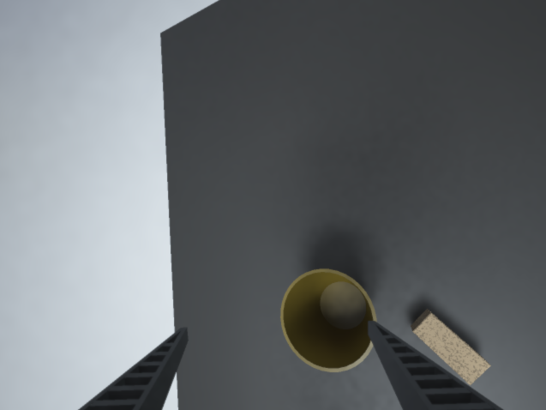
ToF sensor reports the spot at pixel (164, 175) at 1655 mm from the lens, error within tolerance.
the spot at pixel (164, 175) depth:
1655 mm.
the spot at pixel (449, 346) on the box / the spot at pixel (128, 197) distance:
1815 mm.
